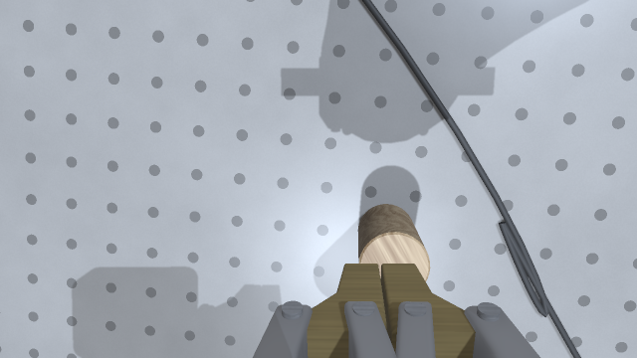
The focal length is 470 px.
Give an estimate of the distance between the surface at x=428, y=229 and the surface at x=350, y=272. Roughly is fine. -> ~14 cm
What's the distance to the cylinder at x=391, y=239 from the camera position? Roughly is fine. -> ~19 cm
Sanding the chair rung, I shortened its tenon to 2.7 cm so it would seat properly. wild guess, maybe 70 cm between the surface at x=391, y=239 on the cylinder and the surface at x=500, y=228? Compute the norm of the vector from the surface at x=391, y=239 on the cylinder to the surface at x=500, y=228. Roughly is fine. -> ~8 cm
